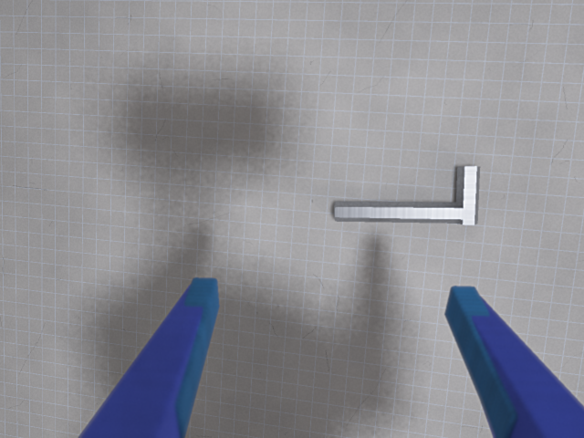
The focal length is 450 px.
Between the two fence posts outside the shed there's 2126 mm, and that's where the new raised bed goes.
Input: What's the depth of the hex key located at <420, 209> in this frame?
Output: 200 mm
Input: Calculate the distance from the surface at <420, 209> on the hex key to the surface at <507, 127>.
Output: 53 mm
